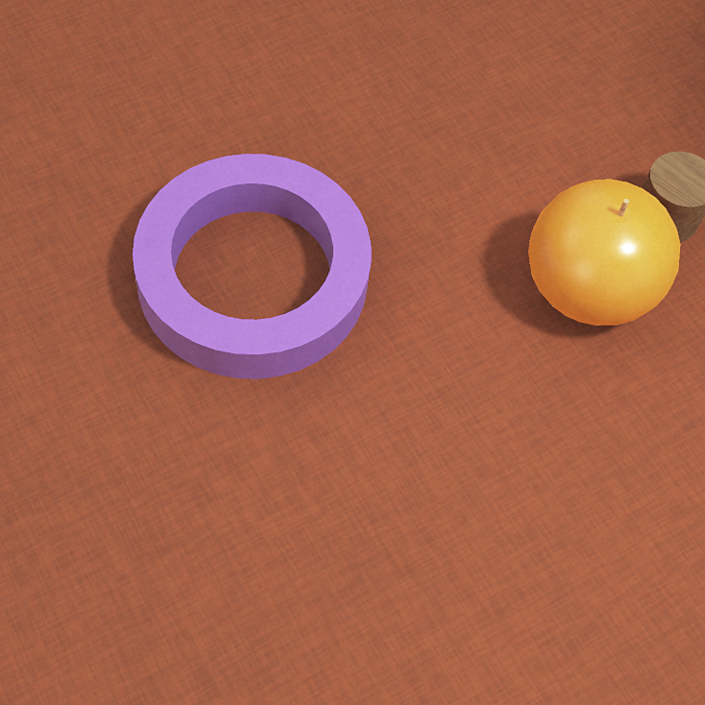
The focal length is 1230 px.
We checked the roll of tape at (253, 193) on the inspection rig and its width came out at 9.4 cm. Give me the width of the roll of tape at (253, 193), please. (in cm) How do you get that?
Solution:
Real size = 9.4 cm (as stated)
Answer: 9.4 cm
